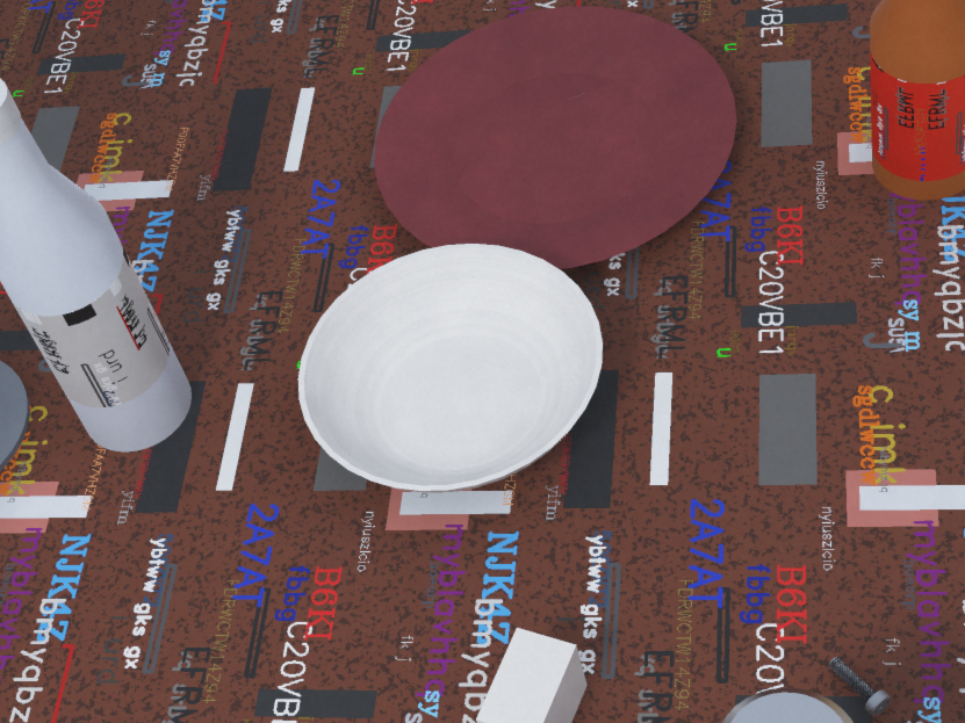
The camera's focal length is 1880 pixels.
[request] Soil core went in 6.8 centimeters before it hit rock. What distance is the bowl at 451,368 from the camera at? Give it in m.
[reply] 0.975 m or so.
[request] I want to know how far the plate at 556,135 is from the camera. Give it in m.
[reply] Around 1.062 m.
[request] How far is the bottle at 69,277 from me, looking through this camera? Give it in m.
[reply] The bottle at 69,277 sits about 0.883 m away.
